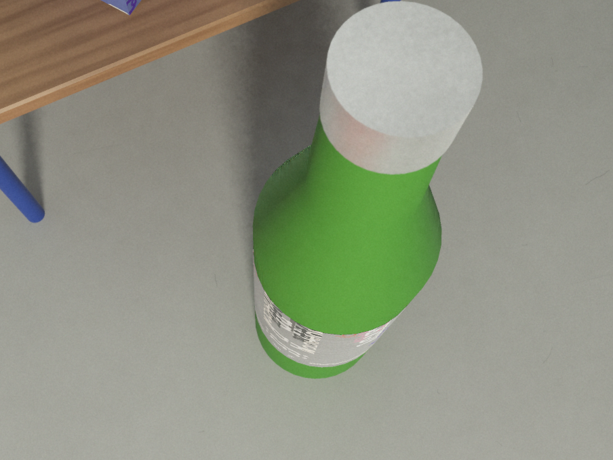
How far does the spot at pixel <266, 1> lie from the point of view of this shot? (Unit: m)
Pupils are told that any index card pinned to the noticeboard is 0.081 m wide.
0.267 m
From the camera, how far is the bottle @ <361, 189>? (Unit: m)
0.159 m
